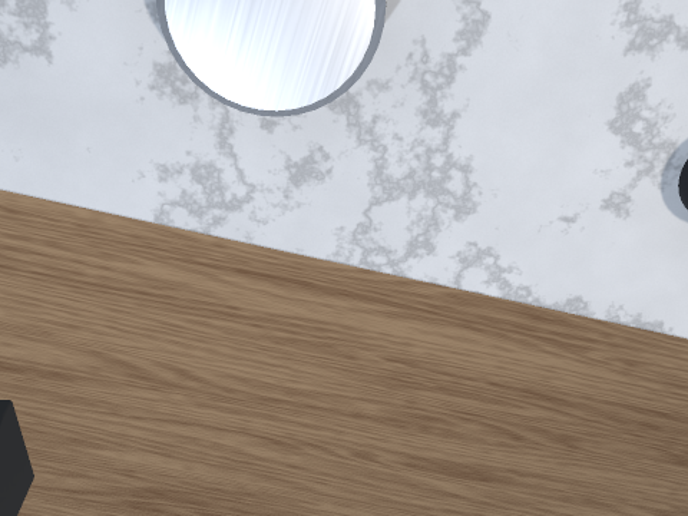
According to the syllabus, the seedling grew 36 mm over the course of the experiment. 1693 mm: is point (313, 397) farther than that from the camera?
no
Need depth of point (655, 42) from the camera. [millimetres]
~323 mm
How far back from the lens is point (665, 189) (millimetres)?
~358 mm
